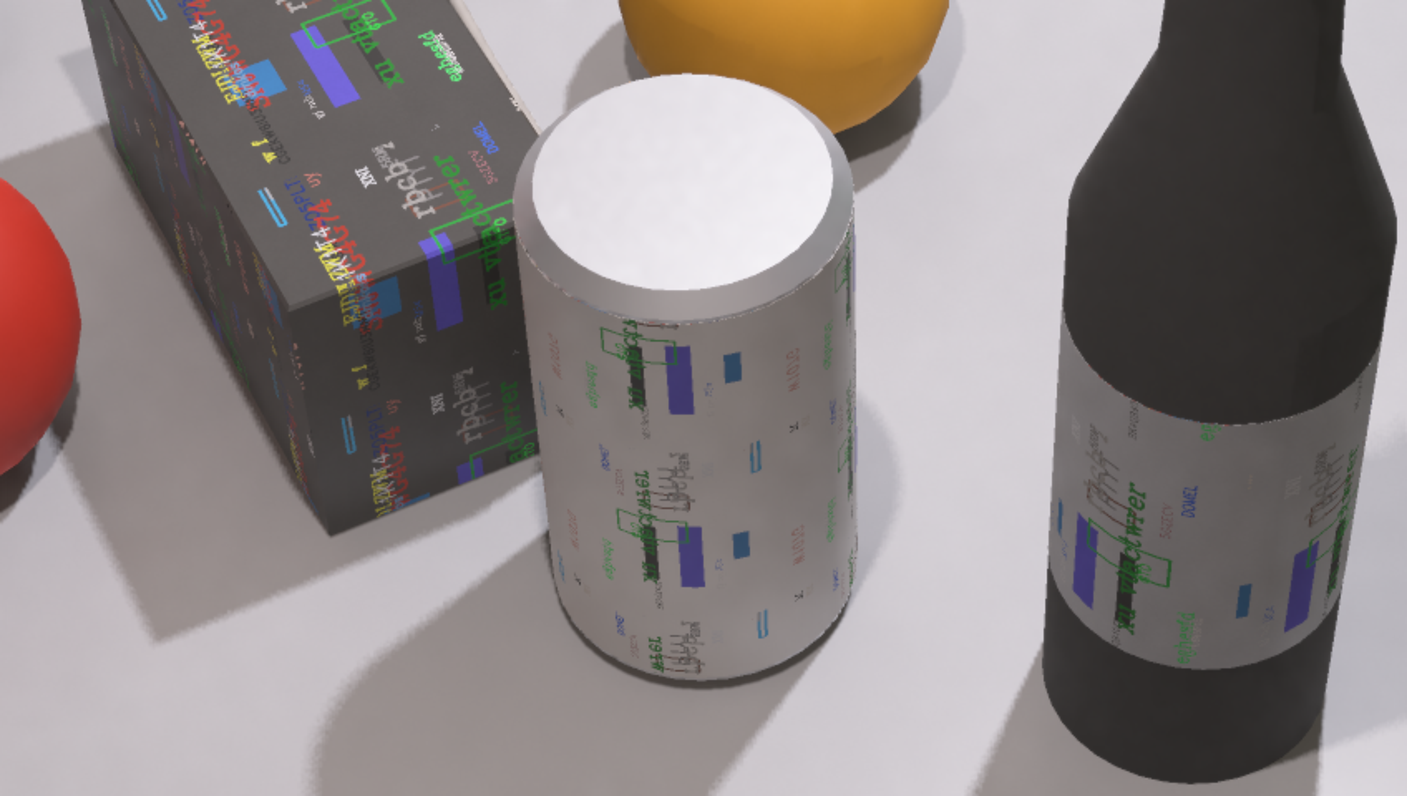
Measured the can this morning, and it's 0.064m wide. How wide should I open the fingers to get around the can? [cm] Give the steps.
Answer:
Real span = 6.4 cm, as given
Answer: 6.4 cm
